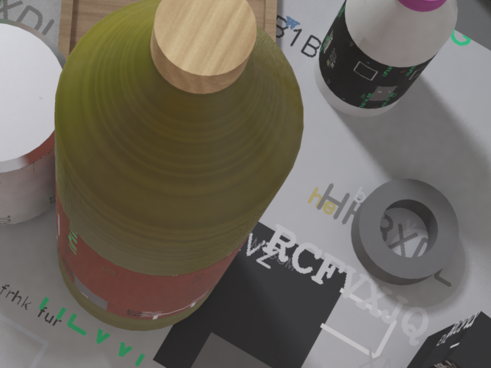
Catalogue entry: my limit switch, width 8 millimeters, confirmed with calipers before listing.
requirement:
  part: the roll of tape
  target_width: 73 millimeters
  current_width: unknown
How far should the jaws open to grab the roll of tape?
around 58 millimeters
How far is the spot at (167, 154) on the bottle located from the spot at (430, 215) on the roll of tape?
around 302 millimeters
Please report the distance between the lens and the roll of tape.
around 666 millimeters
